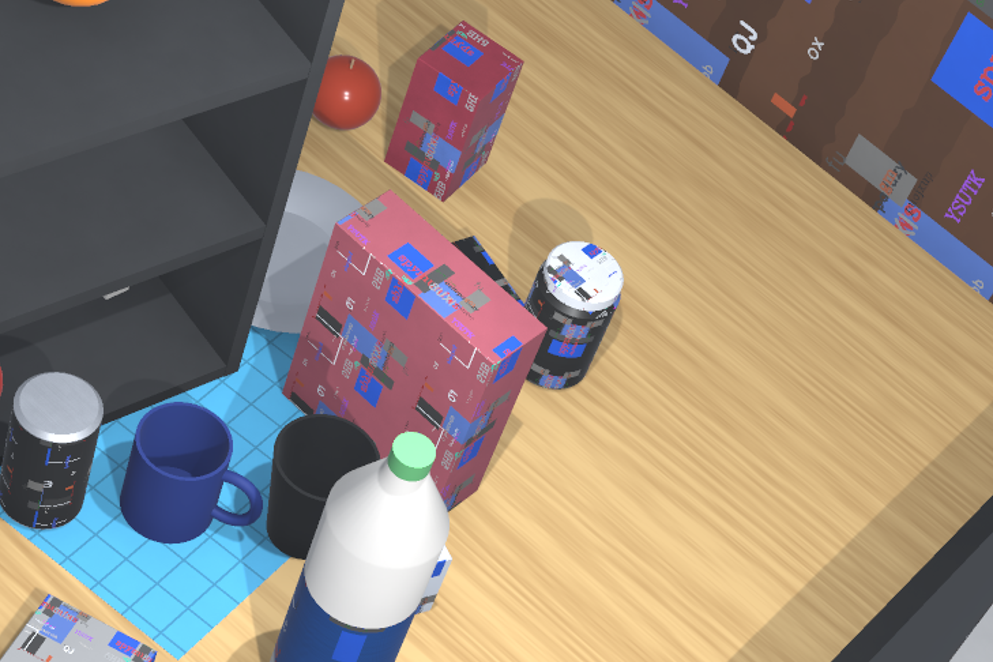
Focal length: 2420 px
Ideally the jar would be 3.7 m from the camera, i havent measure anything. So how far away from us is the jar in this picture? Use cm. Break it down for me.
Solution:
True size ~ 7.2 cm
Opposite edges: (527, 298), (605, 332)
Size in the image = sqrt((605 - 527)**2 + (332 - 298)**2) = 85 px
Distance = focal length * true size / size in the image = 2420 * 7.2 / 85 = 205.0 cm
